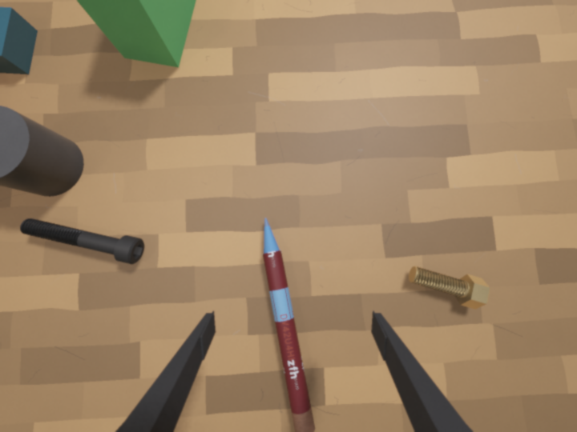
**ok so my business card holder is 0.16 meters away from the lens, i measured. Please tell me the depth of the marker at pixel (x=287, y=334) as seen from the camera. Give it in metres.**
about 0.185 meters

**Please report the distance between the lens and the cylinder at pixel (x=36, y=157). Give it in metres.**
about 0.175 meters

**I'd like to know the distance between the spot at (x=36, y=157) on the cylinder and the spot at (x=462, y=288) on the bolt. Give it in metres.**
about 0.285 meters

